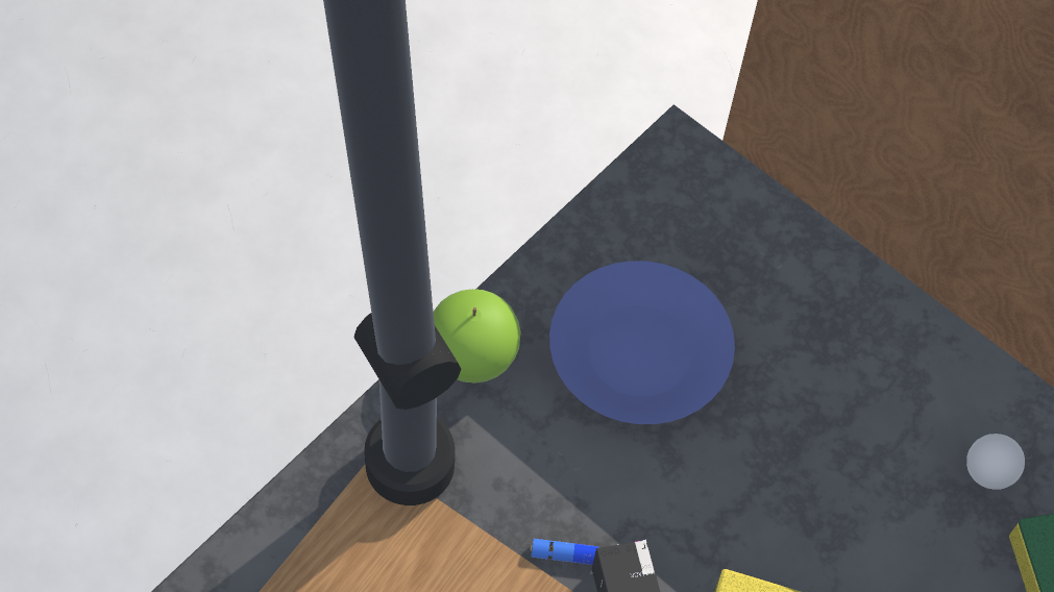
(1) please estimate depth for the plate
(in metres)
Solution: 1.49 m.
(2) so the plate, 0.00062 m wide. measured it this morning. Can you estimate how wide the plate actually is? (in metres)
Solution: I think there's been a mix-up: it looks like 0.15 m, not 0.00062 m.
